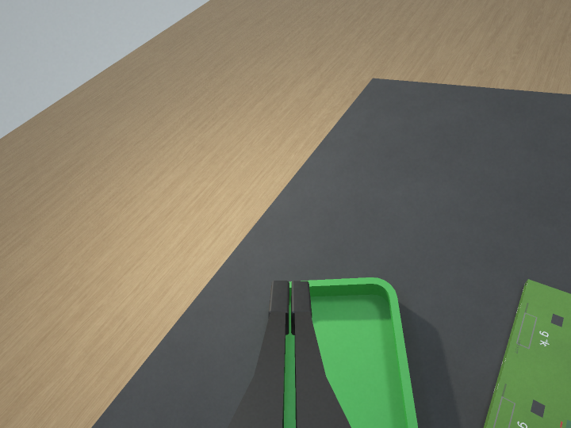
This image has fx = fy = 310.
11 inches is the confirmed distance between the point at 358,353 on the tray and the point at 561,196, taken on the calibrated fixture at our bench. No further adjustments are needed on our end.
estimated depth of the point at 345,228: 15 inches
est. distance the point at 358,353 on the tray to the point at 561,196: 11 inches
